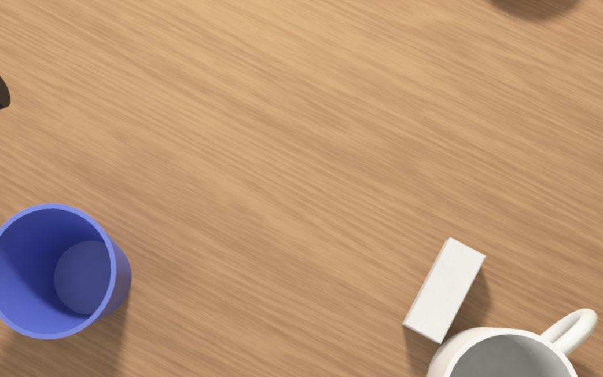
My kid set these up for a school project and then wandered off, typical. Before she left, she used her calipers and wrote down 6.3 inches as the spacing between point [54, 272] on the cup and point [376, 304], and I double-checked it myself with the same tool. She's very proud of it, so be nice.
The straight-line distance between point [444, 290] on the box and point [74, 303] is 7.1 inches.
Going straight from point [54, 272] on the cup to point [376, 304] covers 6.3 inches.
